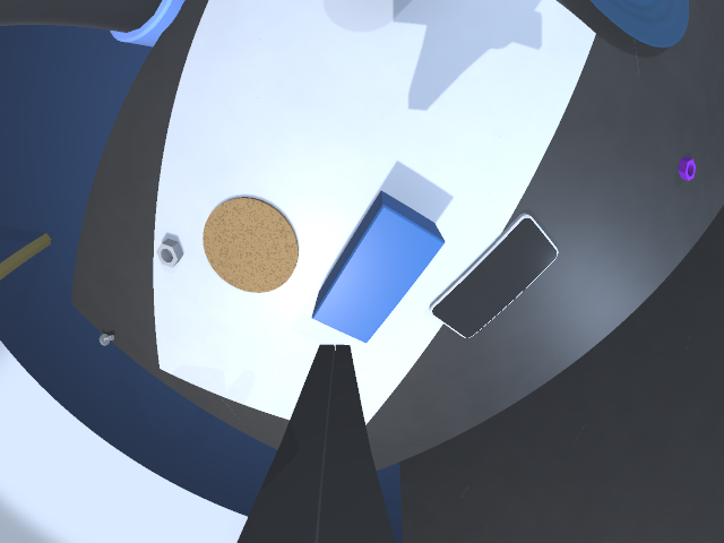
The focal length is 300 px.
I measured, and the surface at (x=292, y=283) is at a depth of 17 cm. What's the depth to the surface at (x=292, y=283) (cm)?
17 cm
